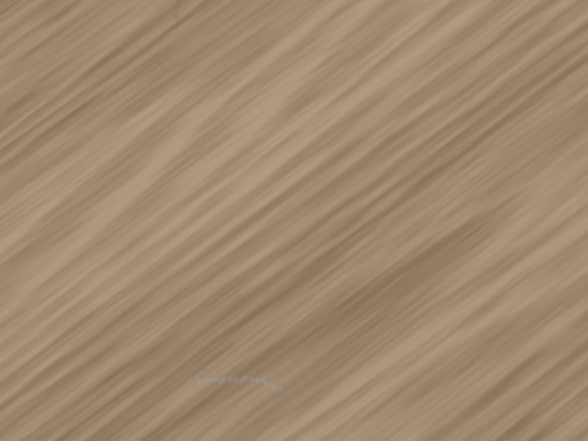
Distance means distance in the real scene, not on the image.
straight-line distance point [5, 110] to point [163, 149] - 2.8 cm
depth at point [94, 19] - 18.5 cm
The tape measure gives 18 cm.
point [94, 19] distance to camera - 18 cm
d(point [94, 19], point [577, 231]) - 8.6 cm
